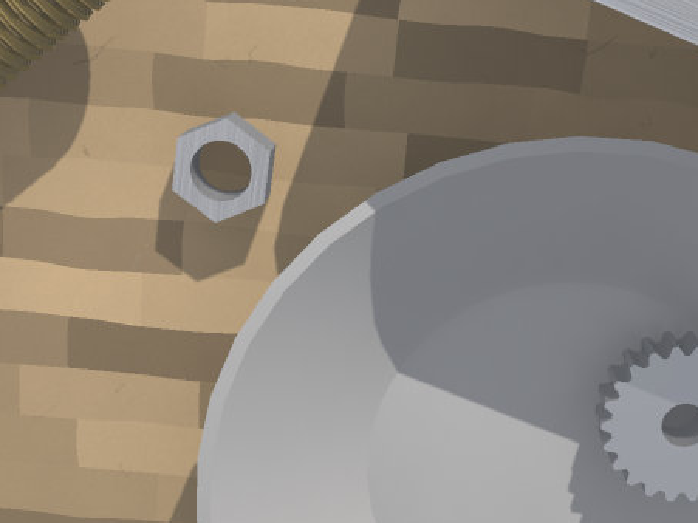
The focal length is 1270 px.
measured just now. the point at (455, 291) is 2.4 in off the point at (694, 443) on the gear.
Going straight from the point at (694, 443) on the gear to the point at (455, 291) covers 2.4 in.
